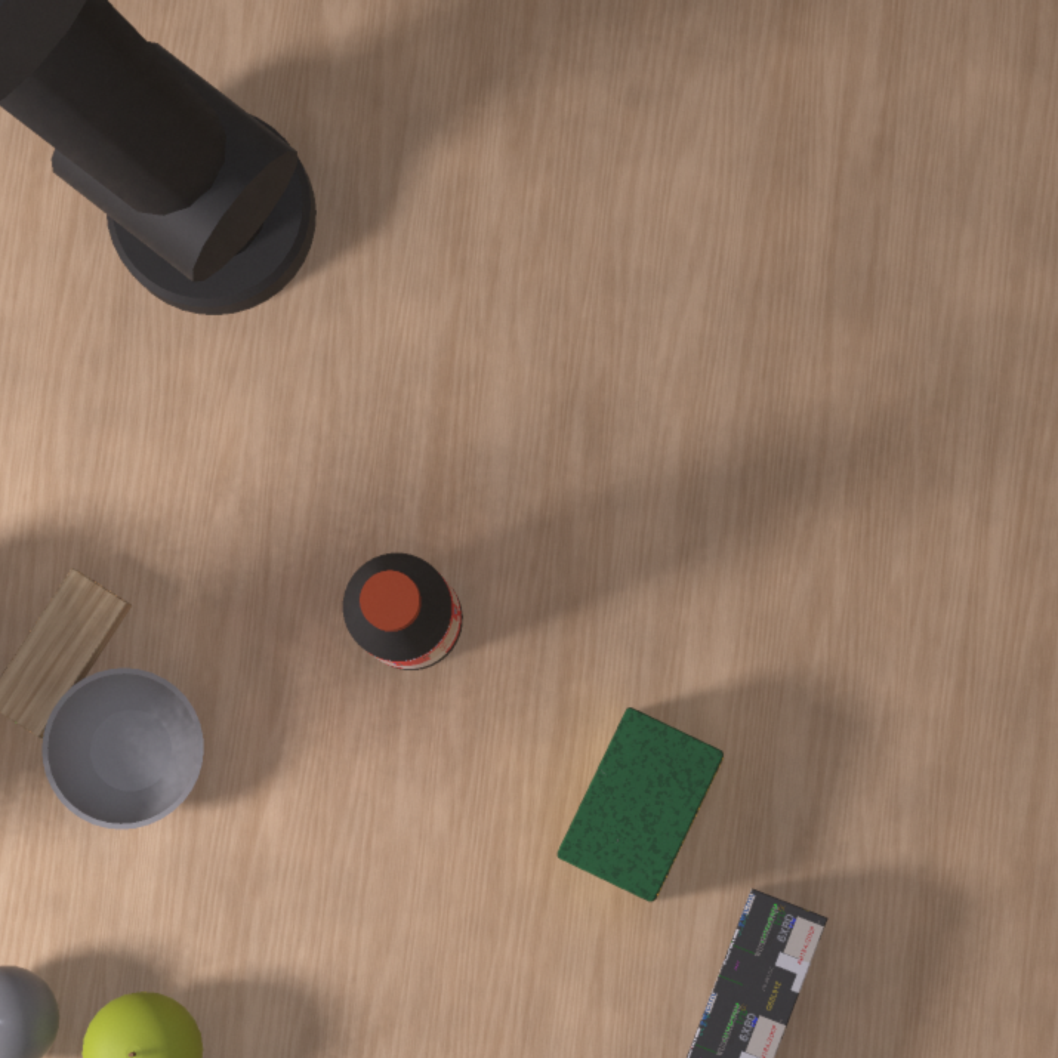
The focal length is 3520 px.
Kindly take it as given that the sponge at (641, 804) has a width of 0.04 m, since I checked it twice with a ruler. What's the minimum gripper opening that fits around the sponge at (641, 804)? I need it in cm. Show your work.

Real size = 4.0 cm, as given
Answer: 4.0 cm
